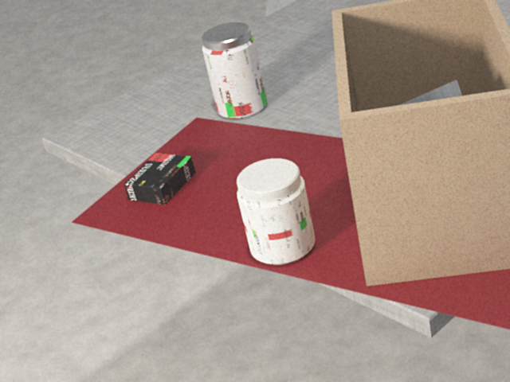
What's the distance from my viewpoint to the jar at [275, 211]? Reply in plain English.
106.6cm, roughly.
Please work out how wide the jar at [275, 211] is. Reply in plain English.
Around 7.9cm, I'd say.
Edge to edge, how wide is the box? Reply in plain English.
It's about 9.3cm across.
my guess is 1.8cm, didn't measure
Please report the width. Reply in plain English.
About 9.3cm.
